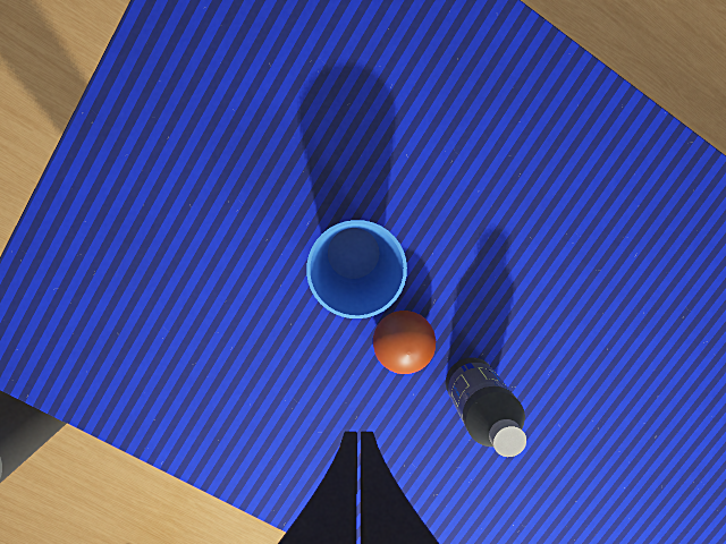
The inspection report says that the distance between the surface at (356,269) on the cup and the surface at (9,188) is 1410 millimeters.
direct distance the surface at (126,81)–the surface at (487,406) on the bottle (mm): 512
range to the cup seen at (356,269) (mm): 543
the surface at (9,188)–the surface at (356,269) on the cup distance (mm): 1410
